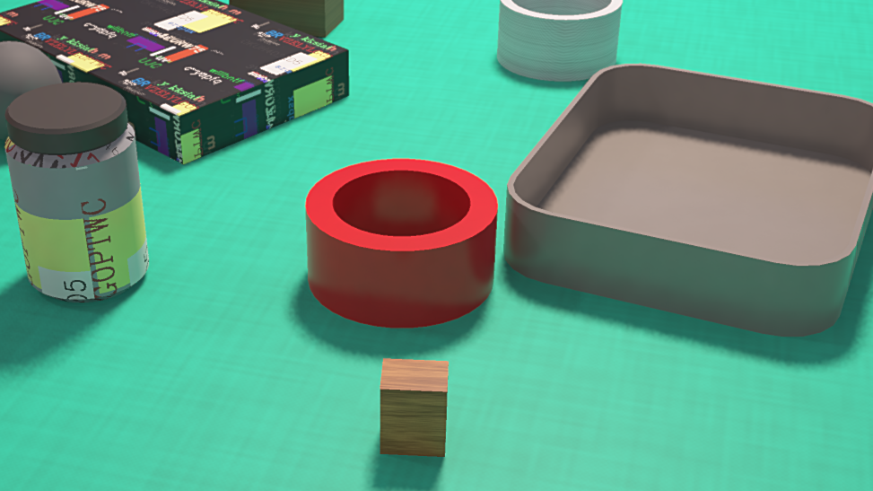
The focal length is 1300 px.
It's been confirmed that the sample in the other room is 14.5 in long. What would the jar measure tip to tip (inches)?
roughly 4.7 in
